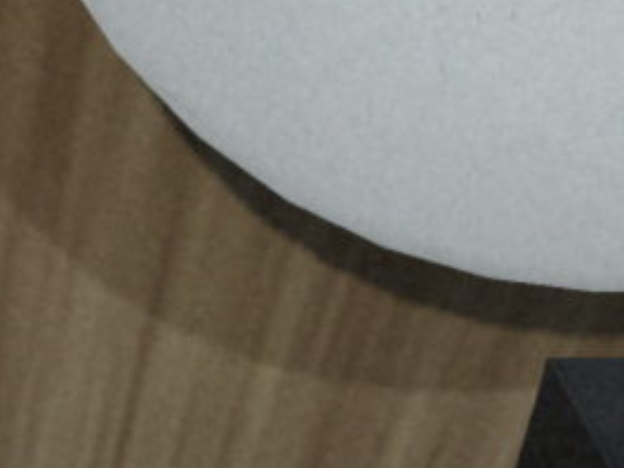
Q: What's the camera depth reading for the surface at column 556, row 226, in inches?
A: Relative to the camera, the surface at column 556, row 226 sits at a depth of 5.1 in.
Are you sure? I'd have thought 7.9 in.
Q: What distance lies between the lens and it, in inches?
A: The distance between the lens and the surface at column 556, row 226 is 5.1 in.
